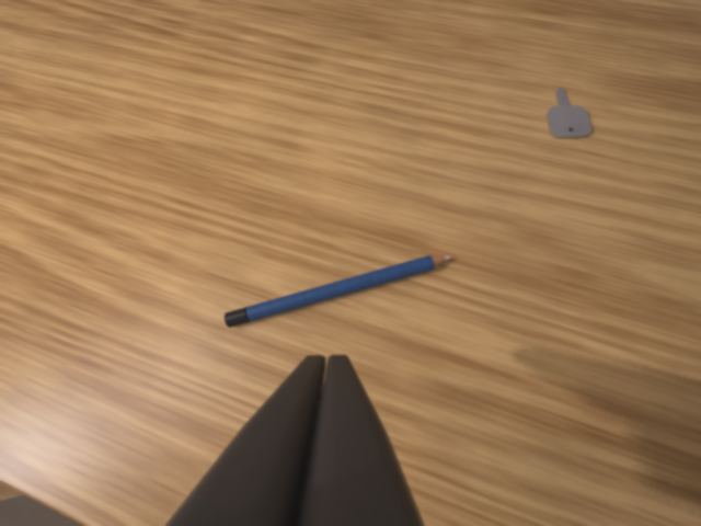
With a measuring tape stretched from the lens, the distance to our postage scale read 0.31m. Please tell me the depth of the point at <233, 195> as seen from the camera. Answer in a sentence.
The distance from the camera to the point at <233, 195> is 0.273m.
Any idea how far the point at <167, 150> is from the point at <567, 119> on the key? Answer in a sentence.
The vector from the point at <567, 119> on the key to the point at <167, 150> has a length of 0.304m.
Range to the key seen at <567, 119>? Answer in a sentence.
The distance between the lens and the key seen at <567, 119> is 0.272m.
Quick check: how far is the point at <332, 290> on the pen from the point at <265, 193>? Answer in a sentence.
The Euclidean distance from the point at <332, 290> on the pen to the point at <265, 193> measures 0.094m.
